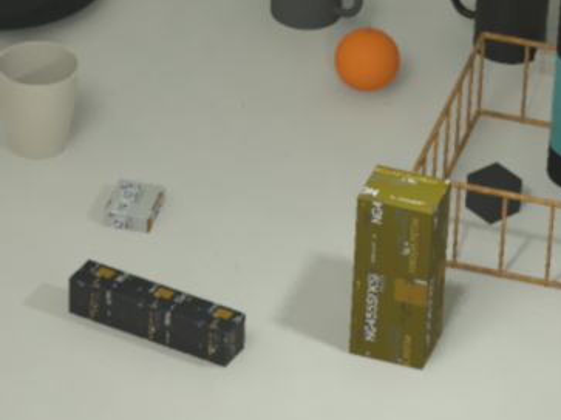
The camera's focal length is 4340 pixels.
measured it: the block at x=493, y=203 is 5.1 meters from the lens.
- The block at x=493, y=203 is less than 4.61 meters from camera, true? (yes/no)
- no
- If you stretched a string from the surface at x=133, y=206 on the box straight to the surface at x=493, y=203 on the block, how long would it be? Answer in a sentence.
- I get 0.42 meters.
